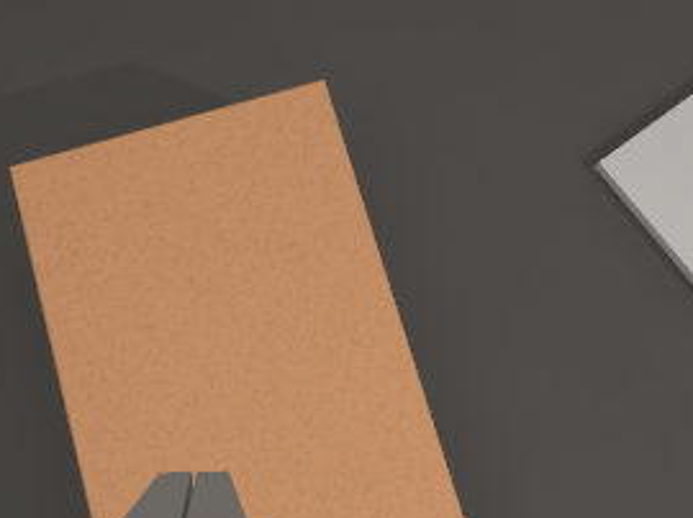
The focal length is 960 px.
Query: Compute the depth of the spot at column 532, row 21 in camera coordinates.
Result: ~38.9 centimeters.
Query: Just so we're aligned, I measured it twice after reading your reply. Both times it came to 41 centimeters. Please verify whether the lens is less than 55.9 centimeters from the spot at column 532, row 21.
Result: Yes.
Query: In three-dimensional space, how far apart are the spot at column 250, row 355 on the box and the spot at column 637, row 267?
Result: ~16.8 centimeters.
